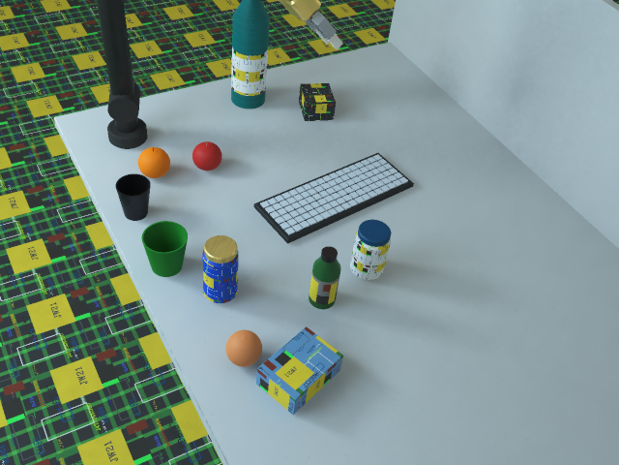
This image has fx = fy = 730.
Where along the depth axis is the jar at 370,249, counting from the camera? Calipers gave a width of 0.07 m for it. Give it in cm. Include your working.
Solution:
Physical size ≈ 7.0 cm (from the question)
Edge pixels: (354, 246), (386, 253)
Size in the image = √((386 − 354)² + (253 − 246)²) = 33 px
Distance from the camera = focal length × physical size / size in the image = 730 × 7.0 / 33 = 154.8 cm
